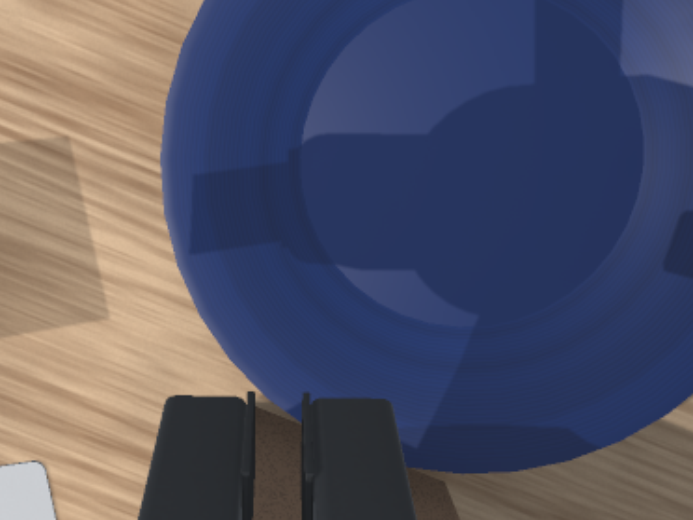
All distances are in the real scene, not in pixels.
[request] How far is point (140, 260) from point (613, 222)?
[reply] about 5.1 inches
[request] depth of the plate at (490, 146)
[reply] about 8.4 inches
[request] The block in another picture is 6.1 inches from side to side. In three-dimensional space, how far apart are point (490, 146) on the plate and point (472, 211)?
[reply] about 0.7 inches
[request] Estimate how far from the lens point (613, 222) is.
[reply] about 8.7 inches
